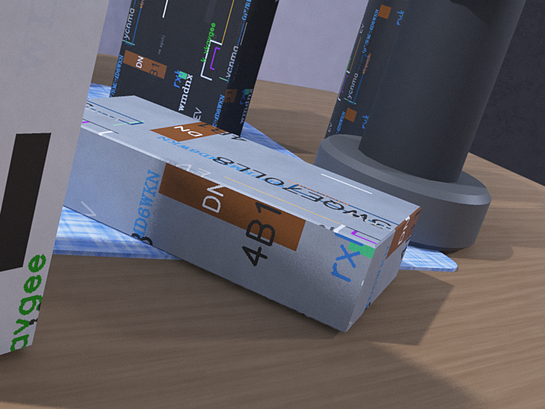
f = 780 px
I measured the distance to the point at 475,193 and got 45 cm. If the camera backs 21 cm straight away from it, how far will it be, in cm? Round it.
Going by the figure you gave, it's 66 cm.
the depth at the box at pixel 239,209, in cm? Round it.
That's 31 cm.
